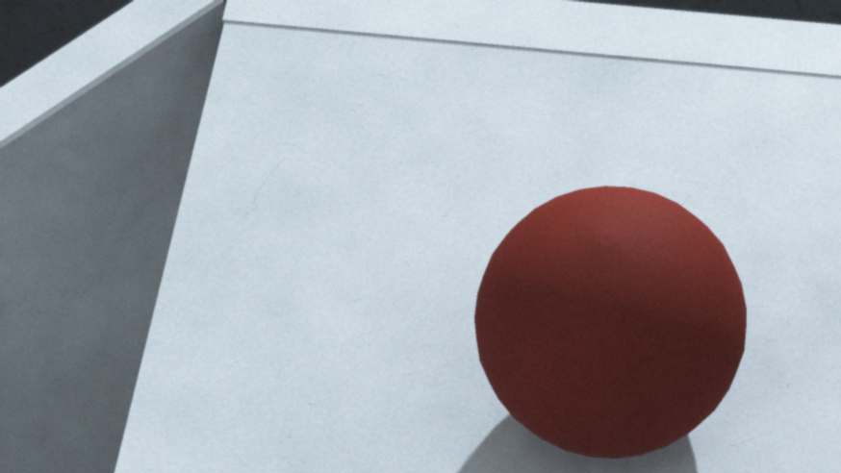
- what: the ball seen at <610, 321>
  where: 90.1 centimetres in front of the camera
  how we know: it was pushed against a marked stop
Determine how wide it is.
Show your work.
Depth ≈ 90.1 cm (given)
Edges: (474, 322), (746, 322)
Size in the image = 746 − 474 = 272 px
Focal length ≈ 4380 px
Physical size = depth × size in the image / focal length = 90.1 × 272 / 4380 = 5.6 cm
